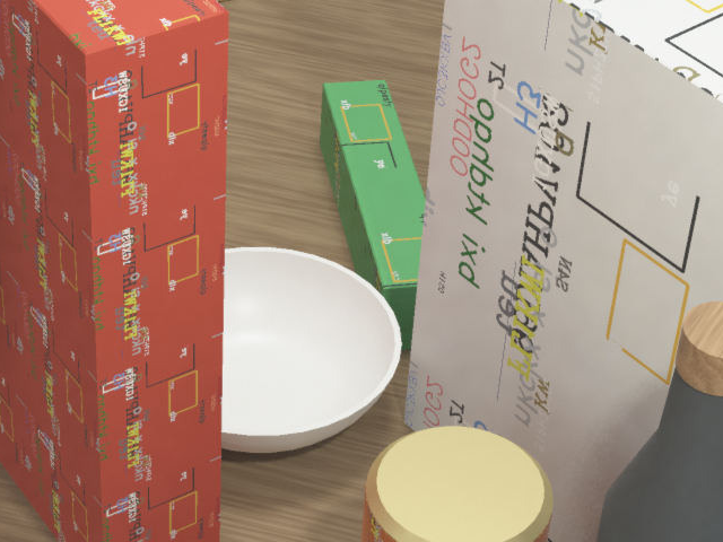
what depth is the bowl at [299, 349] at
1.006m

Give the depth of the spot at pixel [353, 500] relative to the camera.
0.934m

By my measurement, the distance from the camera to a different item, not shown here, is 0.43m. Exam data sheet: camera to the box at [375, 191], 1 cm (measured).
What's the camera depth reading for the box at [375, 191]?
About 1.046m, going by the photo. Is 1 cm a typo?

